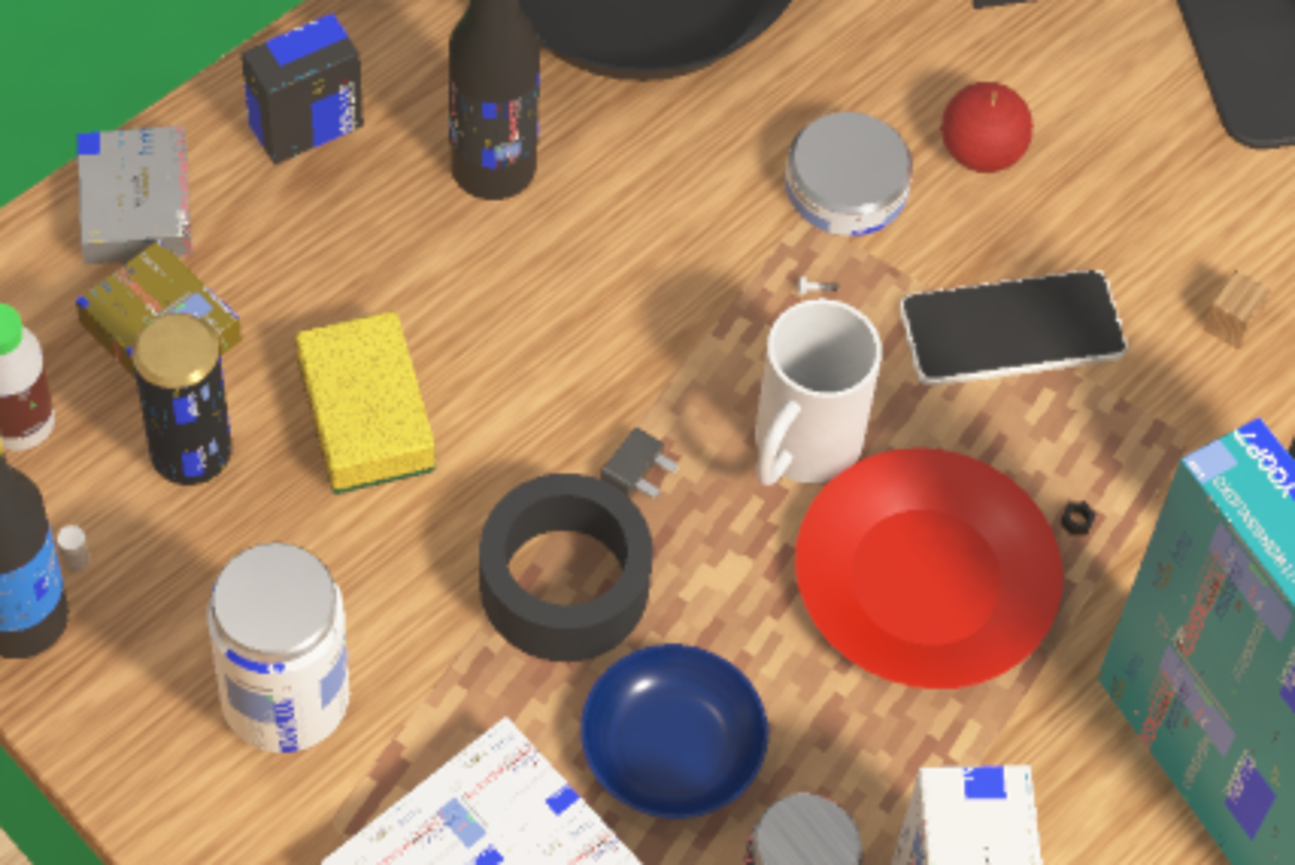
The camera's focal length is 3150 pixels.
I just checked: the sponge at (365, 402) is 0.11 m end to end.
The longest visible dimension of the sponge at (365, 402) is 0.11 m.
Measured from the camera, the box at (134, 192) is 2.12 m away.
